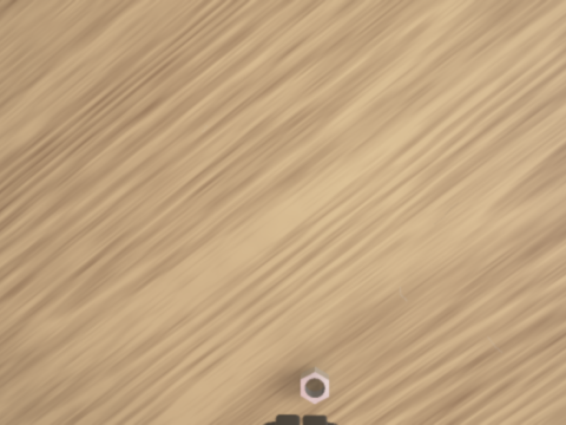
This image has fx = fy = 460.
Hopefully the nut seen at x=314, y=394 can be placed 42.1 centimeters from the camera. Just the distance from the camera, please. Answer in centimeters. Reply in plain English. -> The z-distance from the camera to the nut seen at x=314, y=394 is 15.7 centimeters.
